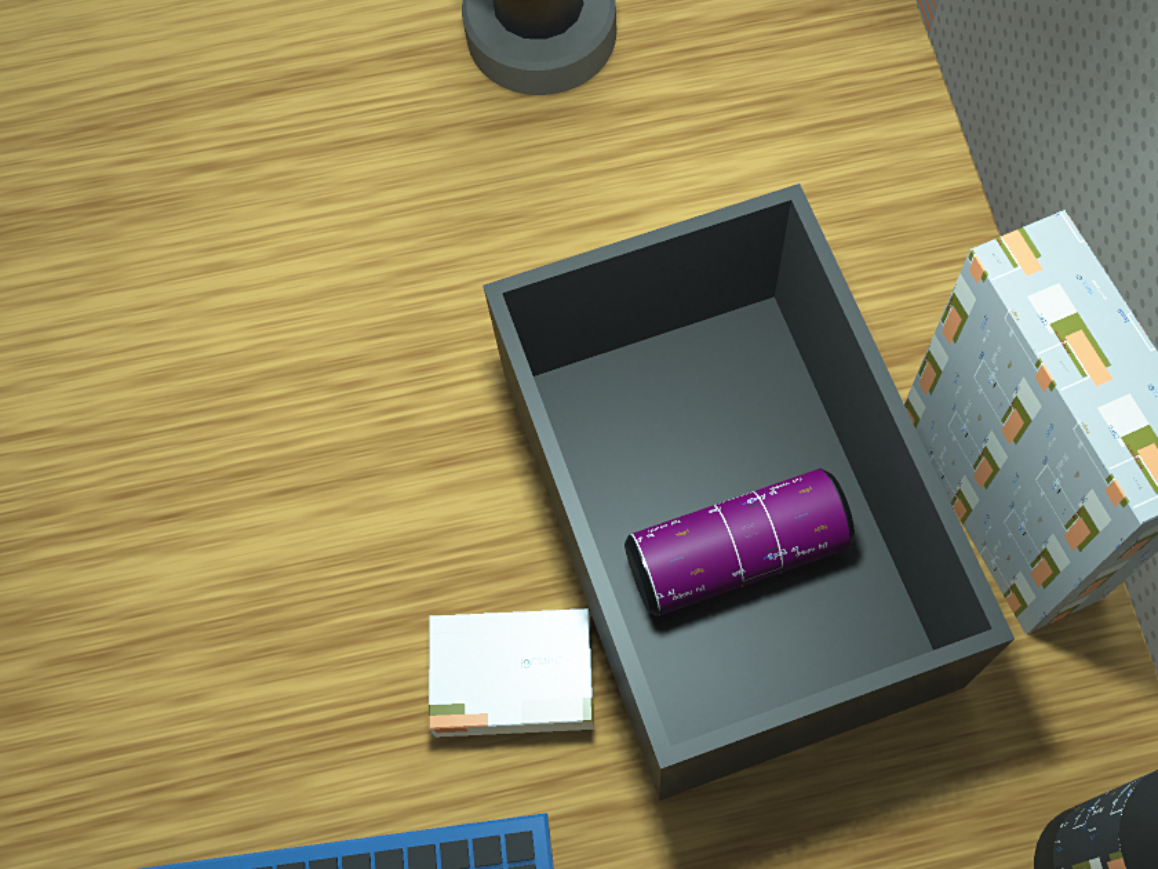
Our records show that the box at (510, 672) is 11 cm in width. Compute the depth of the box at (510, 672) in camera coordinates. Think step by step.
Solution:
True size ≈ 11.0 cm (given)
Edge pixels: (429, 676), (592, 668)
Size in the image = sqrt((592 - 429)^2 + (676 - 668)^2) = 163 px
Focal length ≈ 1320 px
Distance = focal length * true size / size in the image = 1320 * 11.0 / 163 = 89.1 cm
